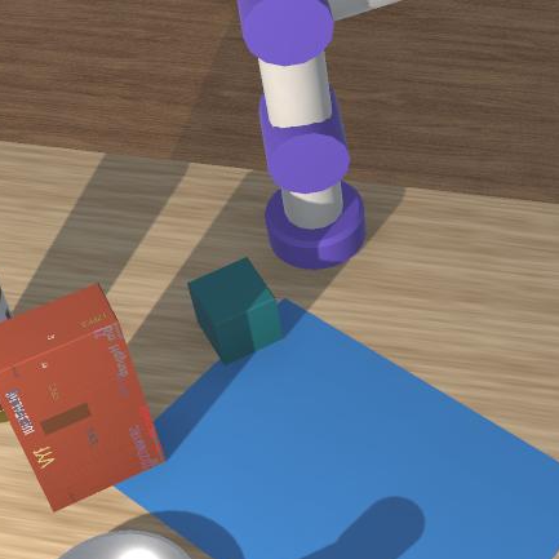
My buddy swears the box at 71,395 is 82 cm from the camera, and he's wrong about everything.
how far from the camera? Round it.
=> It's 89 cm away.
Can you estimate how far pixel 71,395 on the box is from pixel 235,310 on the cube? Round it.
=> Roughly 17 cm in a straight line.
